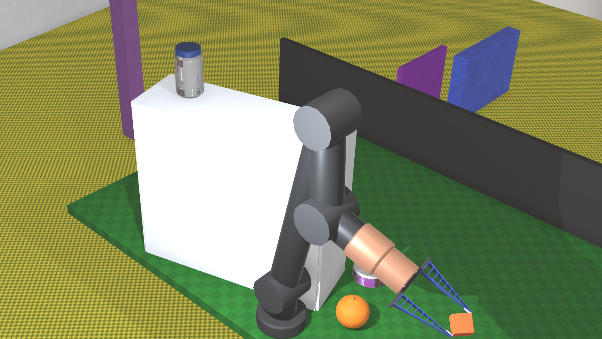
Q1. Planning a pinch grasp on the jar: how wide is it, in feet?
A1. around 0.2 feet

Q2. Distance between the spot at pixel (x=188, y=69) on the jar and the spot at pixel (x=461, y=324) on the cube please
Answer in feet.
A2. around 2.6 feet

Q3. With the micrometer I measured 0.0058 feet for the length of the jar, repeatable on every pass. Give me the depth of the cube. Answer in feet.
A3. around 4.4 feet

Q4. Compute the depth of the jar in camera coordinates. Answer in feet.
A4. around 5.5 feet

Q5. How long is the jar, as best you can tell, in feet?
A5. About 0.4 feet, going by the photo. Is 0.0058 feet a typo?

